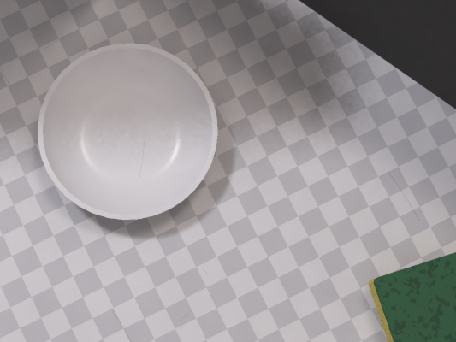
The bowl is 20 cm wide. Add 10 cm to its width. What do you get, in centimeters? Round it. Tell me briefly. It works out to 30 cm.
